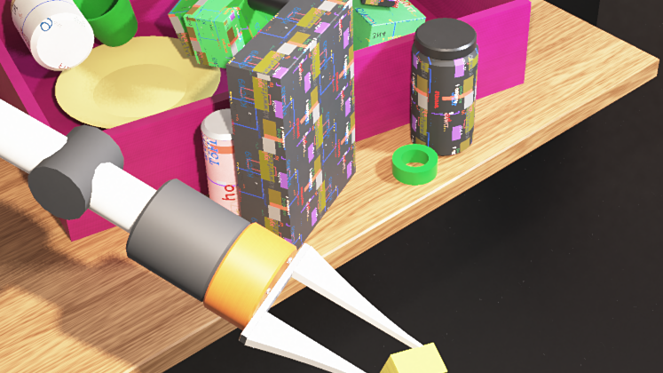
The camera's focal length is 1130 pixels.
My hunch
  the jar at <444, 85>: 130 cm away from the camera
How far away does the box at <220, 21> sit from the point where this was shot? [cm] The camera is 134.2 cm from the box at <220, 21>.
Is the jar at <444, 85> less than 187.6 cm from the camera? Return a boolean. True
